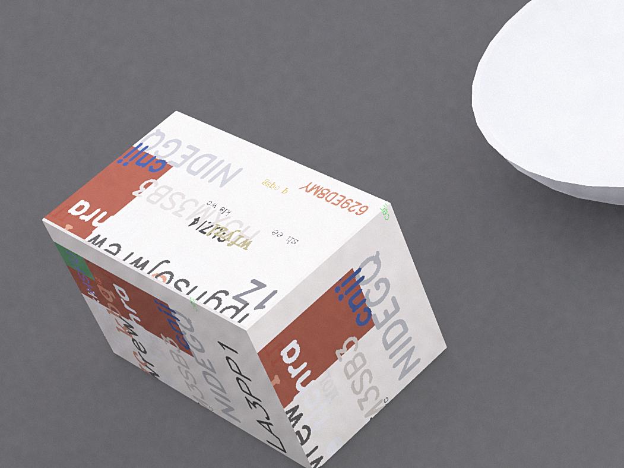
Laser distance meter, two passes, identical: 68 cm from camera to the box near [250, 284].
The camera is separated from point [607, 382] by 69.5 cm.
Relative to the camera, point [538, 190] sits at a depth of 78.9 cm.
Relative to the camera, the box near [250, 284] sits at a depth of 68 cm.
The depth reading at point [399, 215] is 80.6 cm.
